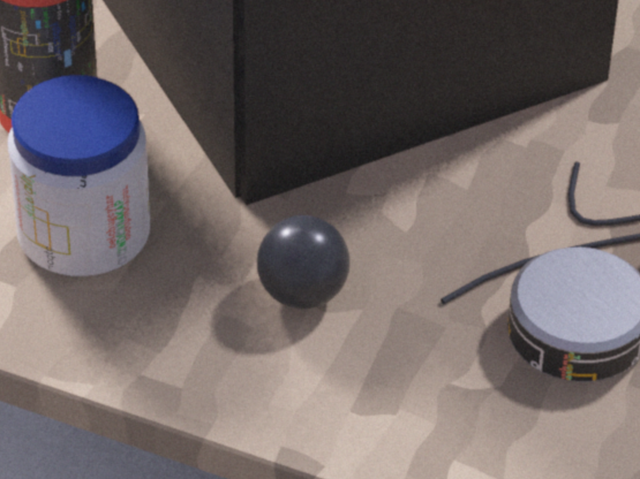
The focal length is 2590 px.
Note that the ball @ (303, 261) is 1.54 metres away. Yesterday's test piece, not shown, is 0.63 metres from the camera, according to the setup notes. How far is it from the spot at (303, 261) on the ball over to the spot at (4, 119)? Straight line: 0.25 metres.
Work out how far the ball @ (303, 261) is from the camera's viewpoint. 1.54 metres.
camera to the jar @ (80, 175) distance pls It's 1.53 metres away.
